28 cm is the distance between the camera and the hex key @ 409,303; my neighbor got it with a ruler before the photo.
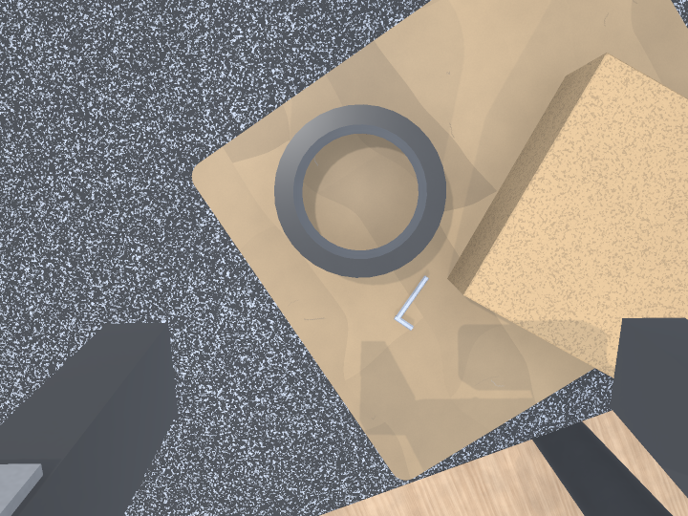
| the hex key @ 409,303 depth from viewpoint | 28 cm. |
